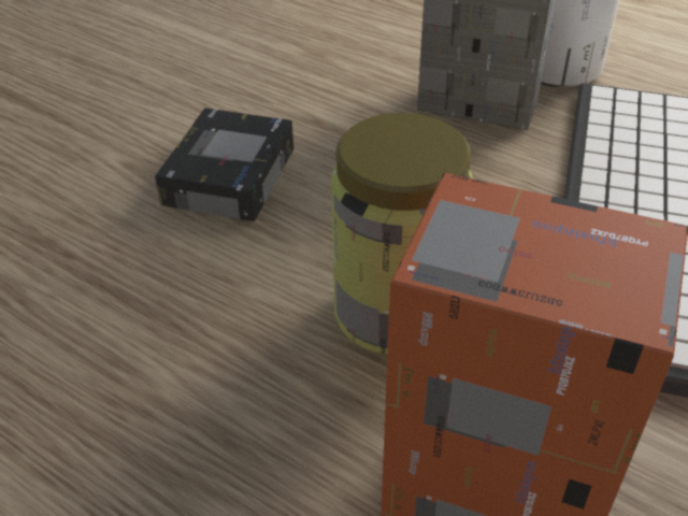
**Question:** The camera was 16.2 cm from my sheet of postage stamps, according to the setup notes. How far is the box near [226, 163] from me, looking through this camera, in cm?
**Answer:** 55.8 cm

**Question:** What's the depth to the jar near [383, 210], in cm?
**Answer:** 39.4 cm

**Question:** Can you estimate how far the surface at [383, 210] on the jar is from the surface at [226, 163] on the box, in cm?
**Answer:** 19.7 cm

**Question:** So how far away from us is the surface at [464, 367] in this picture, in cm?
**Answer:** 28.8 cm

